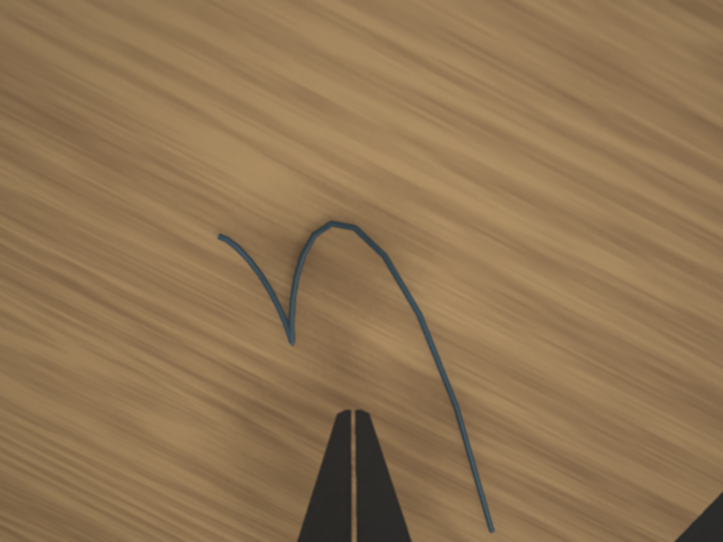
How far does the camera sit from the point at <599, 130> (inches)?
7.4
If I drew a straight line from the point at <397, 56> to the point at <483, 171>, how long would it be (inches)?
2.3
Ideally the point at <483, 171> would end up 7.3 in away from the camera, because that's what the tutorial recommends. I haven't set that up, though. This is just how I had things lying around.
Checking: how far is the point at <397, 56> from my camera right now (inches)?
7.4
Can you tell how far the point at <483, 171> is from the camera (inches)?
7.7
